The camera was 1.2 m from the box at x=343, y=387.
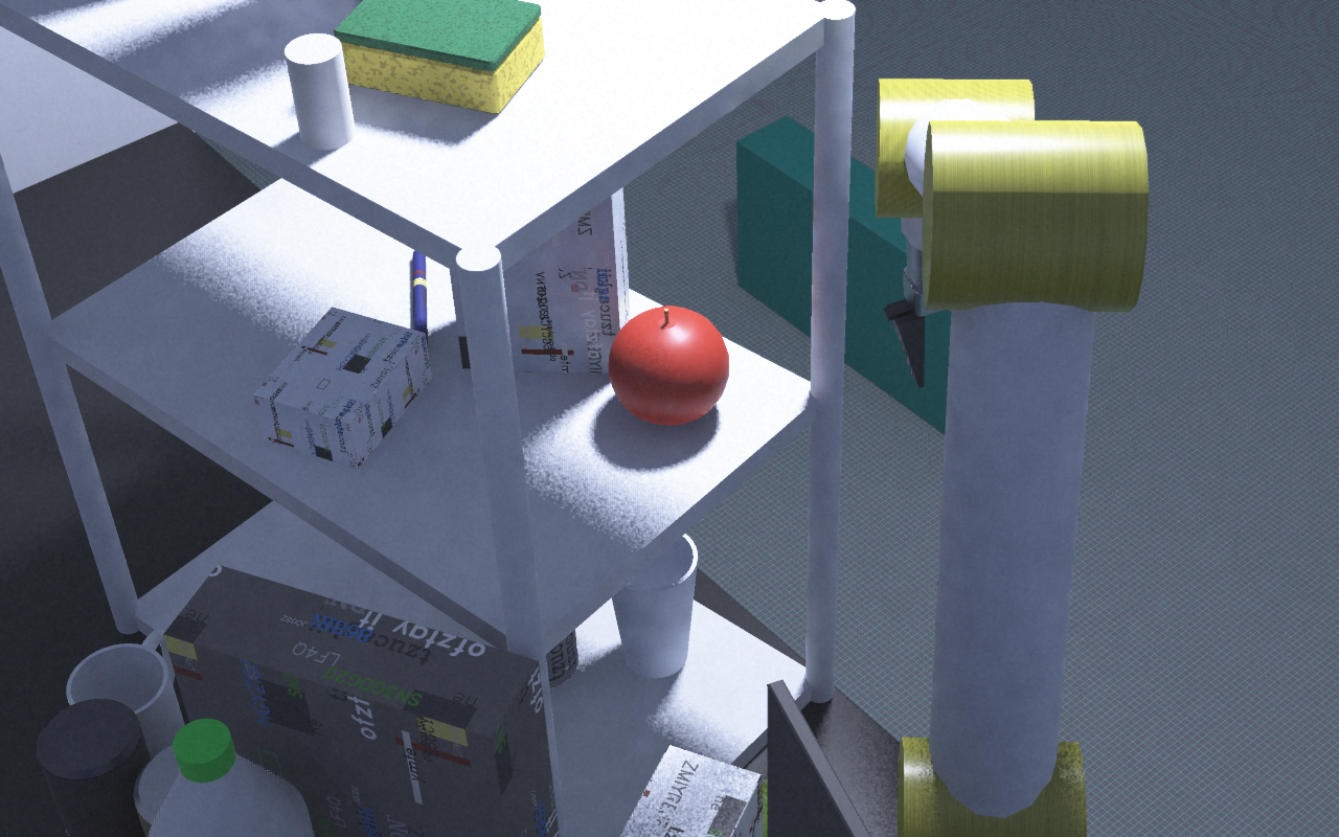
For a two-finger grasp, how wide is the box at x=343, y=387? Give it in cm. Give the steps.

Distance from the camera = 120.0 cm (from the question)
Edges: (292, 448), (392, 324)
Span in pixels = sqrt((392 - 292)^2 + (448 - 324)^2) = 159 px
Focal length ≈ 2050 px
Physical span = distance from the camera * span in pixels / focal length = 120.0 * 159 / 2050 = 9.3 cm
